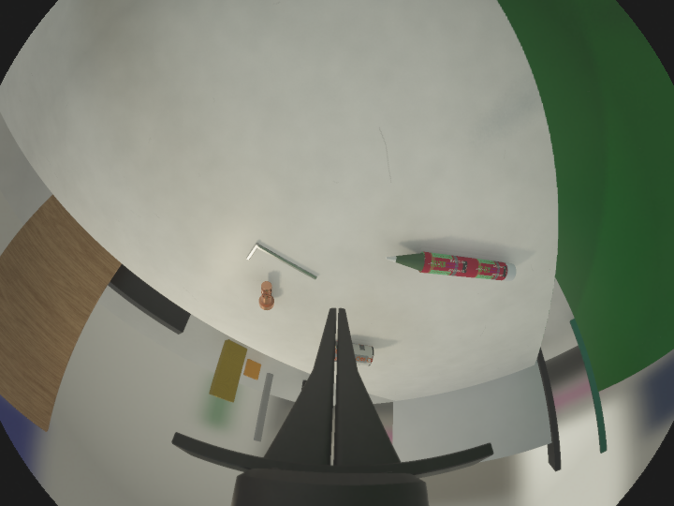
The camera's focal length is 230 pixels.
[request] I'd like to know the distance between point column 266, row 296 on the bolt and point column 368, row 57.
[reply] Approx. 9.3 inches.
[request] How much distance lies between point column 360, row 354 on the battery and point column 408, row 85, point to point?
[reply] Approx. 13.1 inches.
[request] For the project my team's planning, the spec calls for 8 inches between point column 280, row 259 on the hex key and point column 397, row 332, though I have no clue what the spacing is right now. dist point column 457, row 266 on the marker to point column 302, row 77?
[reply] Approx. 7.4 inches.
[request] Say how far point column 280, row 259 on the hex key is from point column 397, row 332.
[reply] Approx. 7.9 inches.
